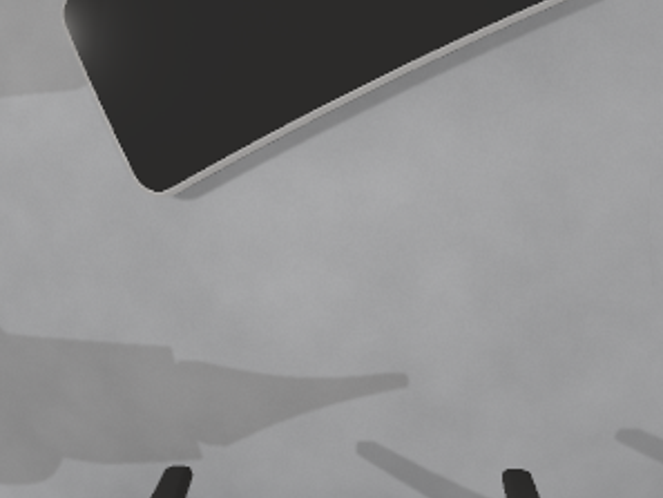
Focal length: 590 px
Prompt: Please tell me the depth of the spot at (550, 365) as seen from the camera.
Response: 168 millimetres

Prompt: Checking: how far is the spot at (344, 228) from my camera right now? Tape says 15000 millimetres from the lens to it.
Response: I think there's been a mix-up: it looks like 165 millimetres, not 15000 millimetres.

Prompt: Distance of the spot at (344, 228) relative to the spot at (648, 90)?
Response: 95 millimetres

